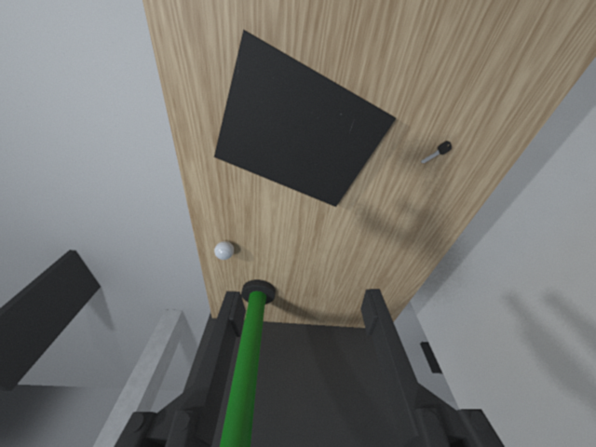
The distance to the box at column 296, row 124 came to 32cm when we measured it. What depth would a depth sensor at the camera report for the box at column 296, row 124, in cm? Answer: 32cm.
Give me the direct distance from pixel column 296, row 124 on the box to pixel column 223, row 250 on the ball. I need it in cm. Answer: ~29.4cm.
